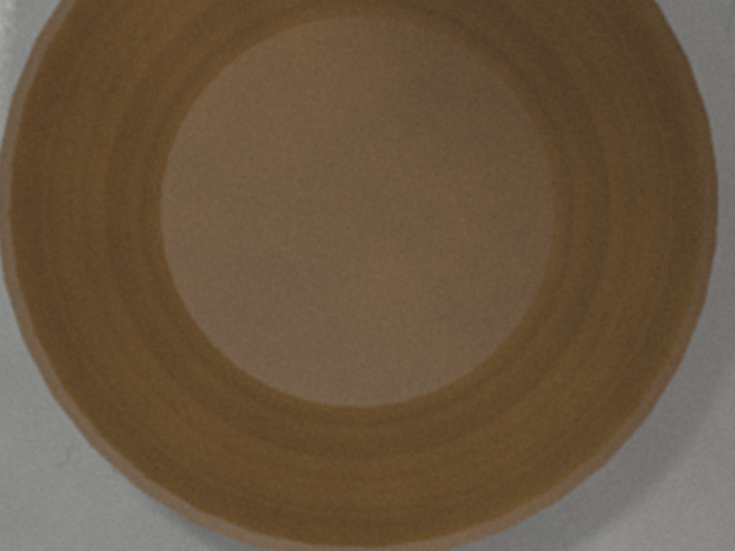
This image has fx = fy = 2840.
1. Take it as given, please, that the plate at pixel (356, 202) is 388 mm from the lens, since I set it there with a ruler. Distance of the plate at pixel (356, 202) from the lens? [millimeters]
388 mm
